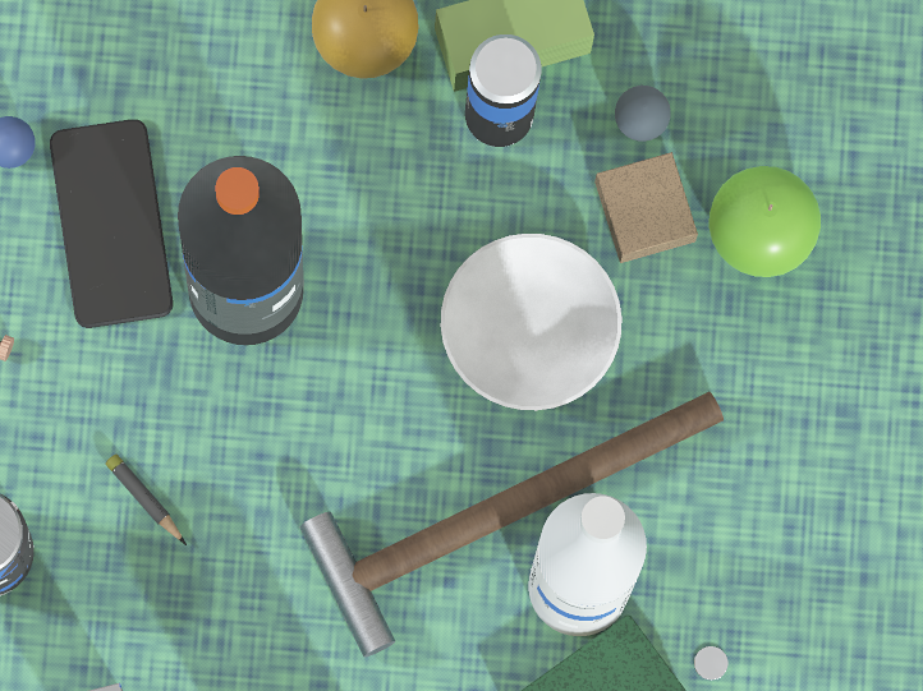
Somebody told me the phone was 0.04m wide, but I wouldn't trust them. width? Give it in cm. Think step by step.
Depth ≈ 330.3 cm
Opposite edges: (63, 230), (159, 216)
Size in pixels = √((159 − 63)² + (230 − 216)²) = 97 px
Focal length ≈ 4320 px
True size = depth × size in pixels / focal length = 330.3 × 97 / 4320 = 7.4 cm
